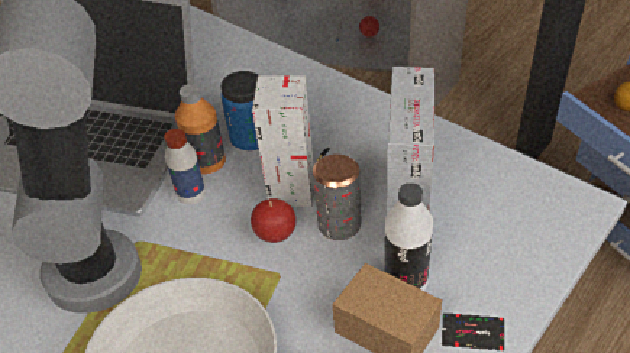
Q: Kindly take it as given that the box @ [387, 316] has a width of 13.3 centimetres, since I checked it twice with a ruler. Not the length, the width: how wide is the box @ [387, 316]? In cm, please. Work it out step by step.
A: Actual size = 13.3 cm (as stated)
No estimate is needed, so the answer is 13.3 cm.
